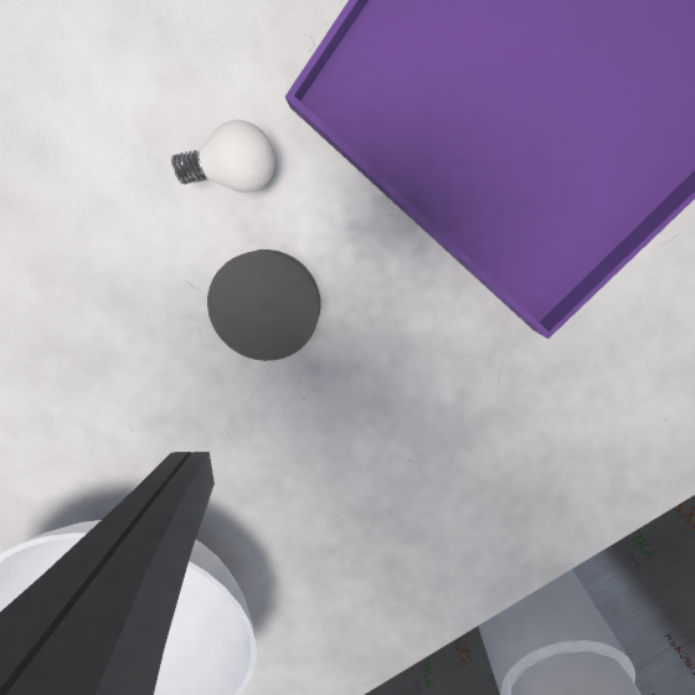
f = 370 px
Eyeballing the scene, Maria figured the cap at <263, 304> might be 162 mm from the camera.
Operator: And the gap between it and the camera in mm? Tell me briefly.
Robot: Roughly 172 mm from the viewpoint.
